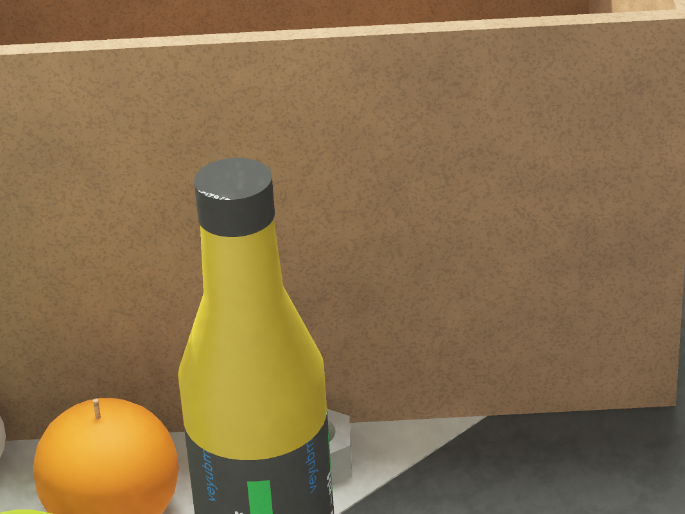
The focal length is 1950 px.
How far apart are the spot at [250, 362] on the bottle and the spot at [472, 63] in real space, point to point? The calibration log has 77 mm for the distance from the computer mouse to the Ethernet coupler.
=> ~187 mm
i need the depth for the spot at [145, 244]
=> It's roughly 922 mm from the lens.
